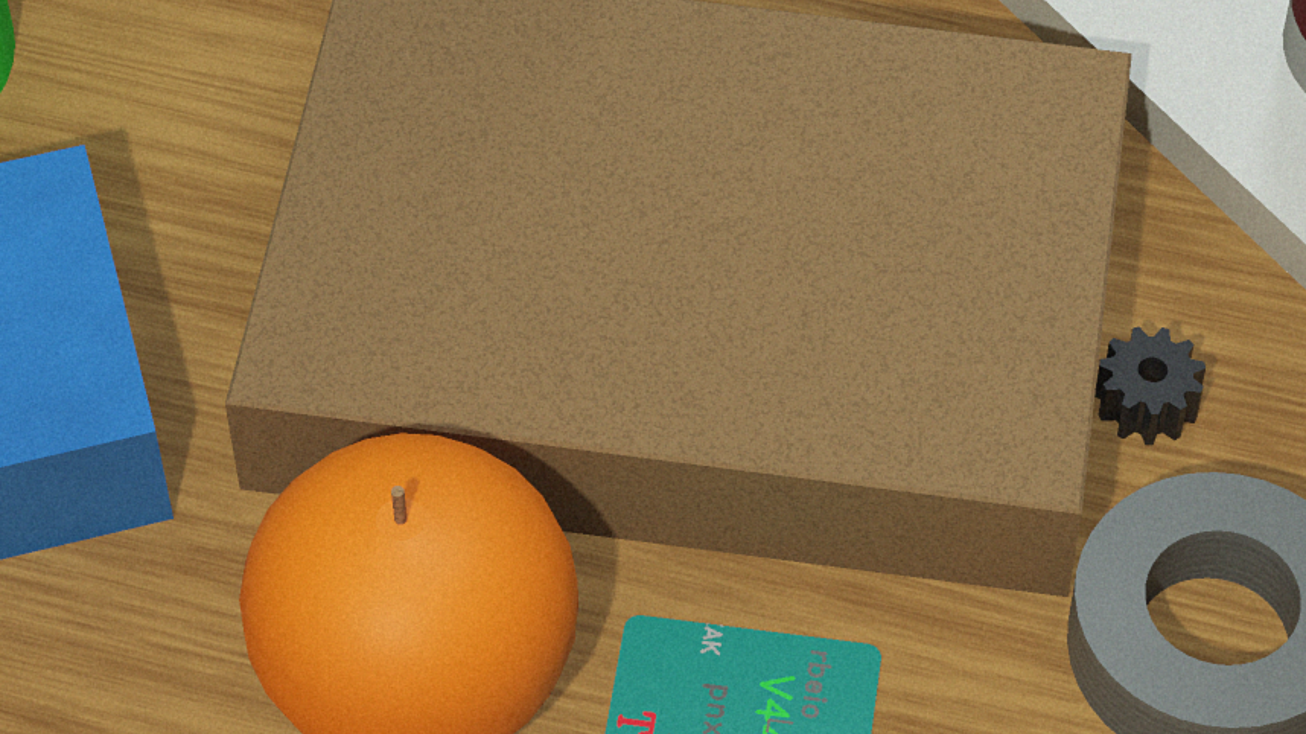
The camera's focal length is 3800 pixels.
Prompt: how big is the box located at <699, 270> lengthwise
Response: 17.6 cm.

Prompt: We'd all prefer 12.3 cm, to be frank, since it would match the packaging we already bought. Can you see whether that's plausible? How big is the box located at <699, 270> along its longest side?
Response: 17.6 cm.

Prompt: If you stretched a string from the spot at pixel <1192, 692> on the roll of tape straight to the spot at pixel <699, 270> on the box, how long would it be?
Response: 13.7 cm.

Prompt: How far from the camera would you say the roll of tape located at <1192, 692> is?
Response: 76.5 cm.

